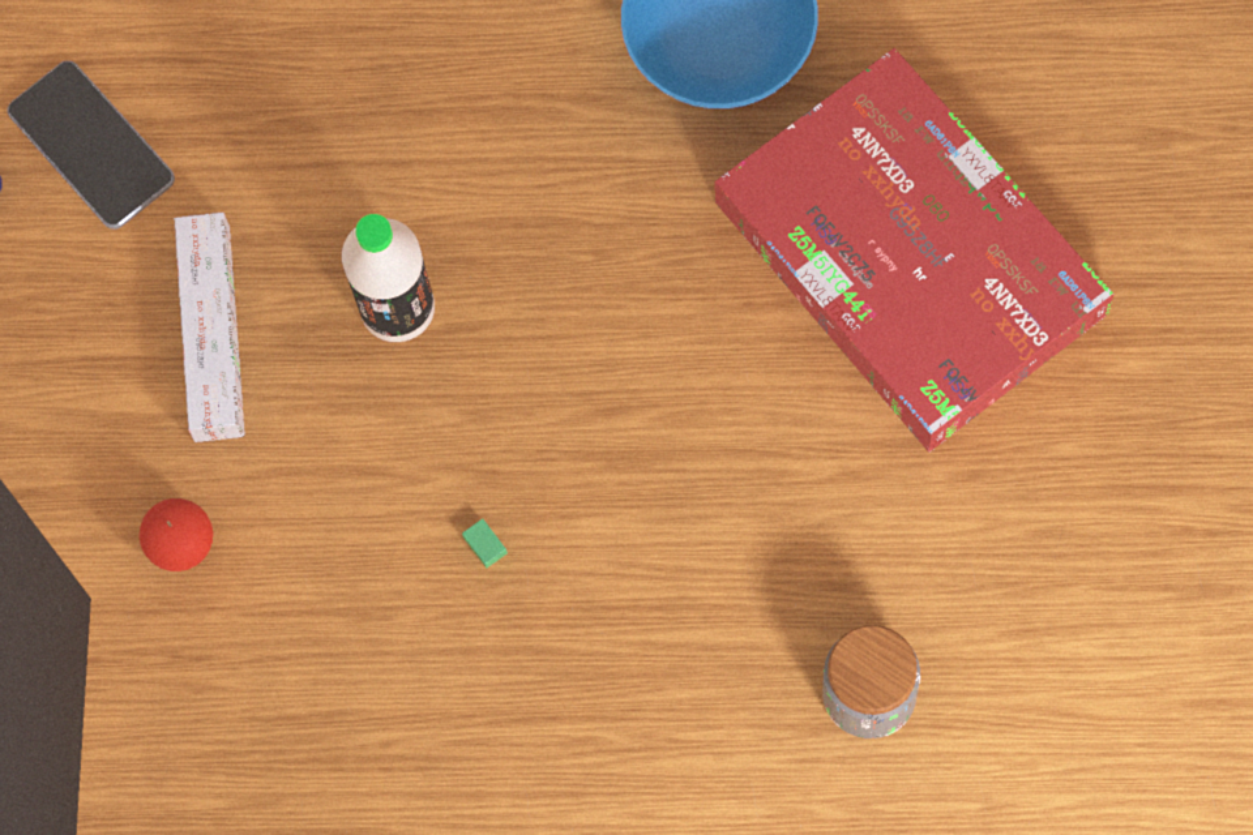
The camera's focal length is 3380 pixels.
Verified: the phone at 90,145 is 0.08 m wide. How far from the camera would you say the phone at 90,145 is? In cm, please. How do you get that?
Actual size = 8.0 cm (your figure)
Endpoints: (59, 172), (123, 116)
Size in the image = sqrt((123 - 59)^2 + (172 - 116)^2) = 85 px
Distance = focal length * actual size / size in the image = 3380 * 8.0 / 85 = 318.1 cm
